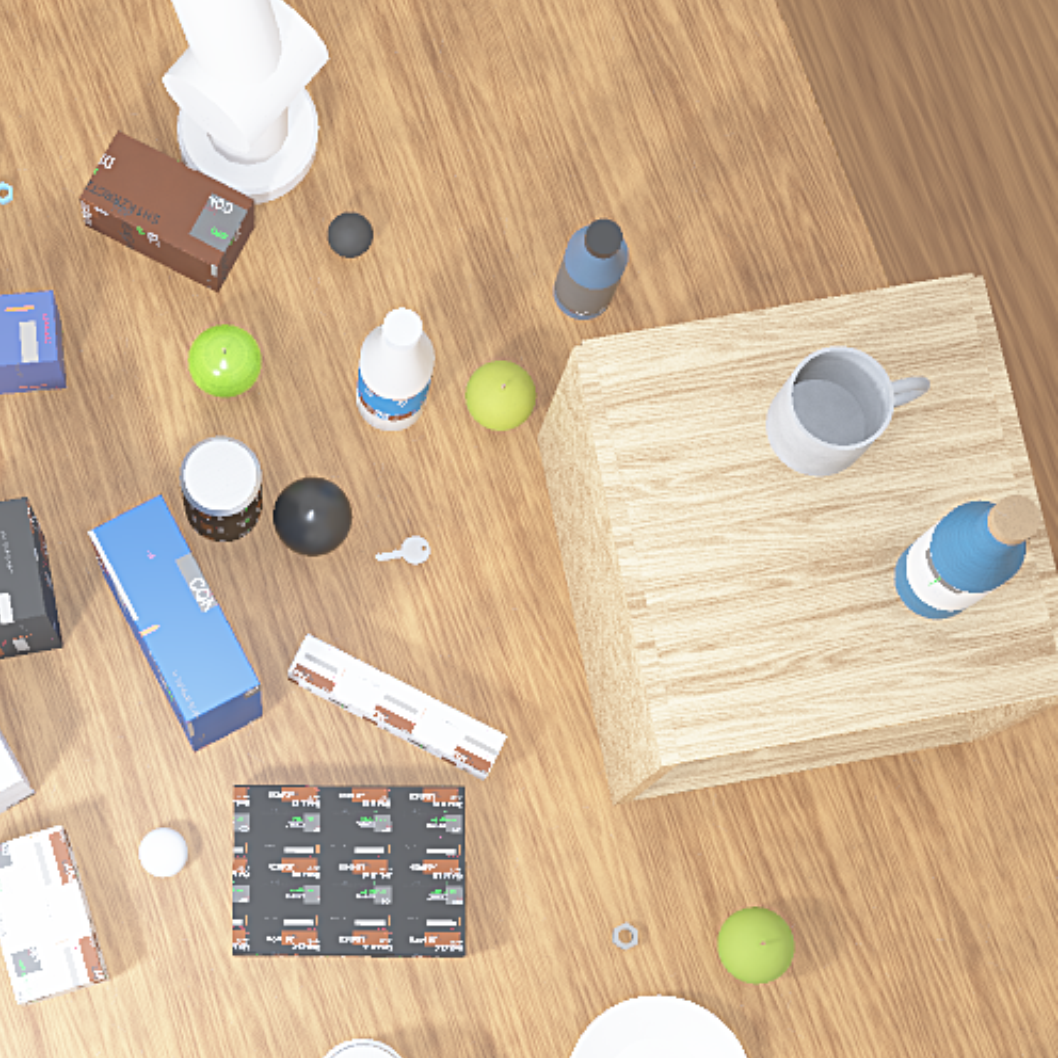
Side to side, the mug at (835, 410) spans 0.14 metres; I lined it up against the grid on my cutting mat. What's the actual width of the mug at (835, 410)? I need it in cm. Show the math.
True size ≈ 14.0 cm, as given
Answer: 14.0 cm
